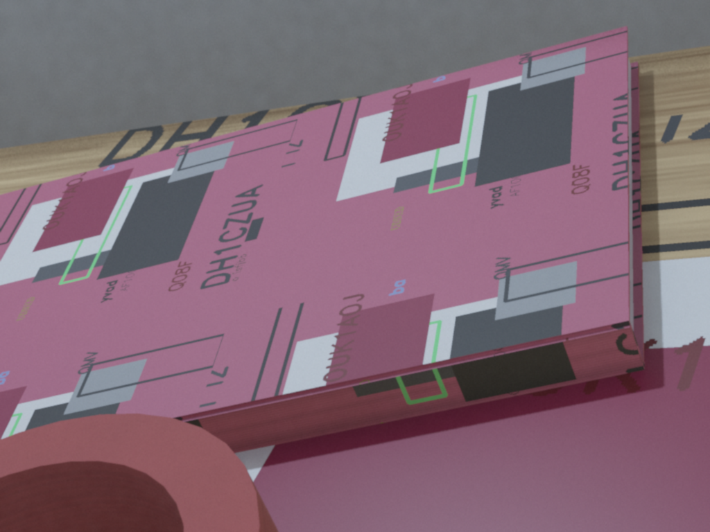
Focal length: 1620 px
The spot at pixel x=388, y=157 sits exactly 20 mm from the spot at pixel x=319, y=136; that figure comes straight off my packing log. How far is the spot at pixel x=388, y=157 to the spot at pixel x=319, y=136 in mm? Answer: 20
